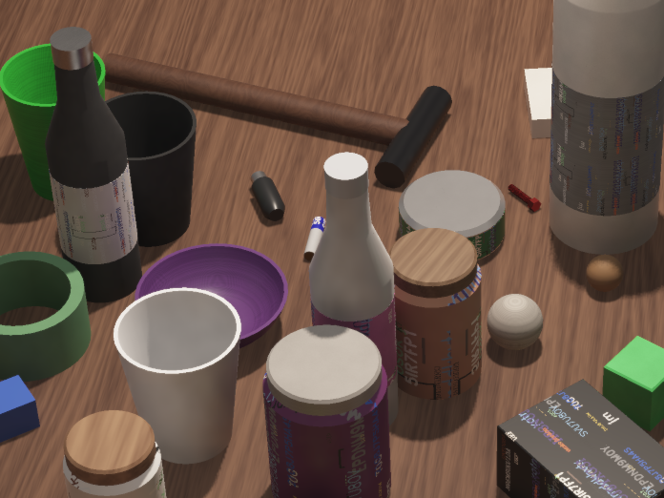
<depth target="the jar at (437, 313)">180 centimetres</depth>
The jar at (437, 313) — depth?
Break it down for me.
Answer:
Depth = 180.0 cm (given)
There's nothing to calculate: the depth is 180.0 cm.
